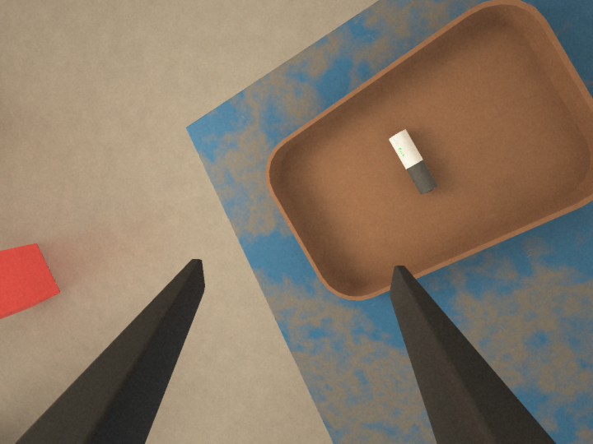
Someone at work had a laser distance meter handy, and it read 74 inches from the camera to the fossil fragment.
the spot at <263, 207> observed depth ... 16 inches.
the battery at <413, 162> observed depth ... 13 inches.
